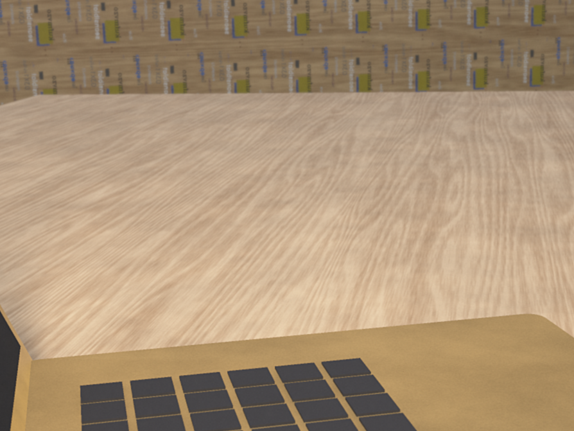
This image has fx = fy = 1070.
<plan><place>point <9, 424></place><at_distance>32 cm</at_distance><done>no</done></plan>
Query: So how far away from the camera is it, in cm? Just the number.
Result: 35.3
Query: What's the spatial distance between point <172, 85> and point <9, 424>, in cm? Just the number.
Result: 286.3
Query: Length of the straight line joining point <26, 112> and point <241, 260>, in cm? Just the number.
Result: 81.8
